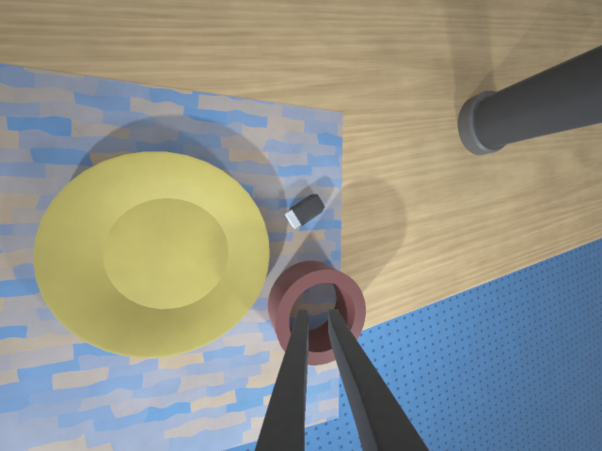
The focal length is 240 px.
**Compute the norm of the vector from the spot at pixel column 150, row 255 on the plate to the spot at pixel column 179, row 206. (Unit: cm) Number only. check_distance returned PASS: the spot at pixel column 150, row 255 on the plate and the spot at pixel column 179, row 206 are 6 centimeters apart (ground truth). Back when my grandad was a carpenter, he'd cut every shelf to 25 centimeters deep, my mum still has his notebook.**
6

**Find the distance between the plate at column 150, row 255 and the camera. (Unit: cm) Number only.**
25.4

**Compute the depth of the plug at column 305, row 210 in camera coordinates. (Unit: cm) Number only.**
29.2

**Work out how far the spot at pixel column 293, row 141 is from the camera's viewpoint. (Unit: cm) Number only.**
29.7

